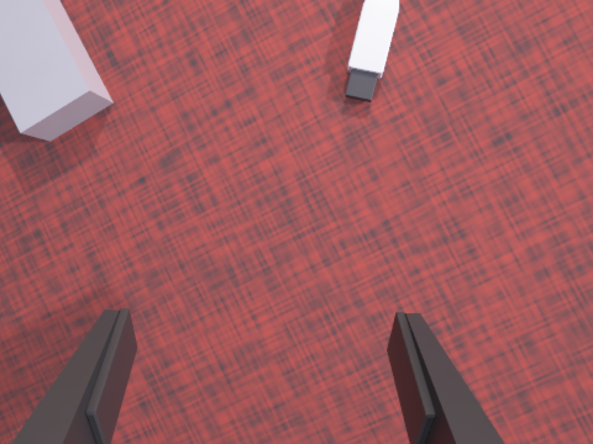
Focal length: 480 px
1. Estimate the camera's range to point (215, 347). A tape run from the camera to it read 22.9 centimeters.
22.9 centimeters
